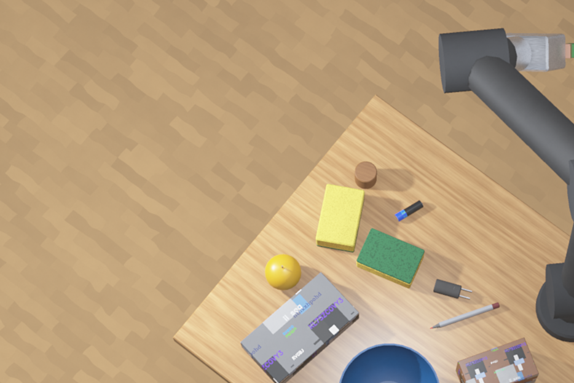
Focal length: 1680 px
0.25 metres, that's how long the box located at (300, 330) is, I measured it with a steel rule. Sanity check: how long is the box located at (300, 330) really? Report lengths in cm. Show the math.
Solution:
Actual size ≈ 25.0 cm (from the question)
No estimate is needed, so the answer is 25.0 cm.
